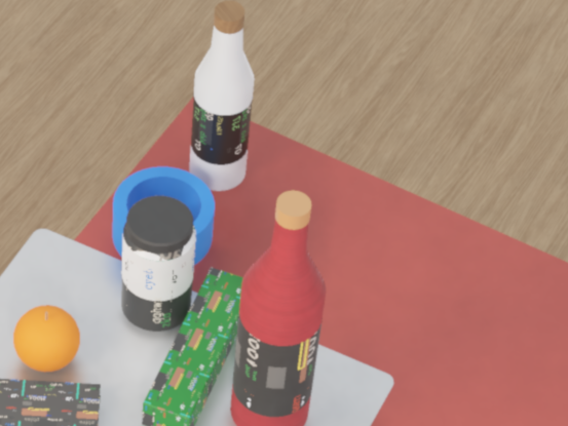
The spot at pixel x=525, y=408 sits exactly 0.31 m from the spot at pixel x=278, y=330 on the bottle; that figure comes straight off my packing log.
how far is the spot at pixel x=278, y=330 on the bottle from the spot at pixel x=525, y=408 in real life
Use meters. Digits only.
0.31
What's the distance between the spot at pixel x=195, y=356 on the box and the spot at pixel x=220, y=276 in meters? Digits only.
0.1
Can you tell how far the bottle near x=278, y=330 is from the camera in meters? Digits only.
1.86
